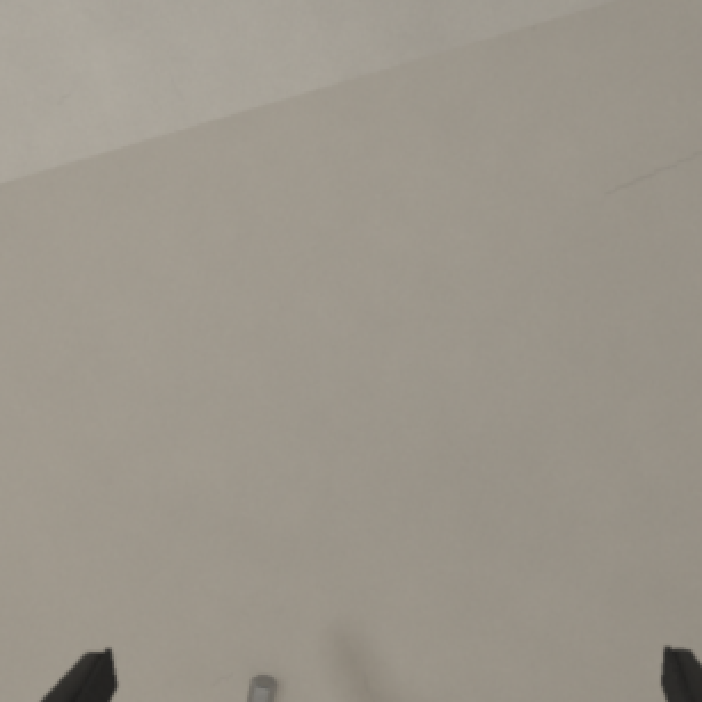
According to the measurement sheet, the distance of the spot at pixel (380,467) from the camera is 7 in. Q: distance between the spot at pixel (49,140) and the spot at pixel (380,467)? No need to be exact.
3 in
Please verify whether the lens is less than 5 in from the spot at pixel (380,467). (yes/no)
no
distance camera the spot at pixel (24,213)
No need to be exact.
7 in
